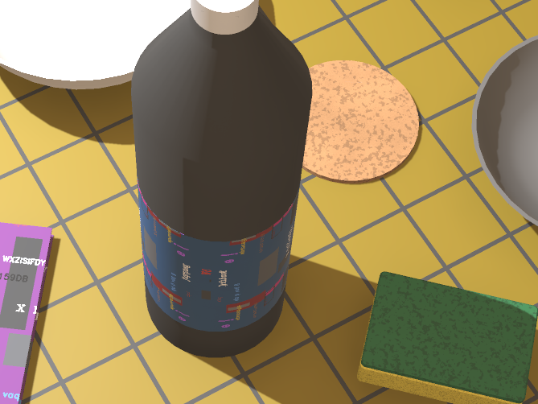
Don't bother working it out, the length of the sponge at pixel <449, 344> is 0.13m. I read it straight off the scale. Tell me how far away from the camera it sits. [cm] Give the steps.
Physical span ≈ 13.0 cm (from the question)
Endpoints: (368, 325), (530, 363)
Span in the image = sqrt((530 - 368)^2 + (363 - 325)^2) = 166 px
Focal length ≈ 1350 px
Distance from the camera = focal length * physical span / span in the image = 1350 * 13.0 / 166 = 105.7 cm
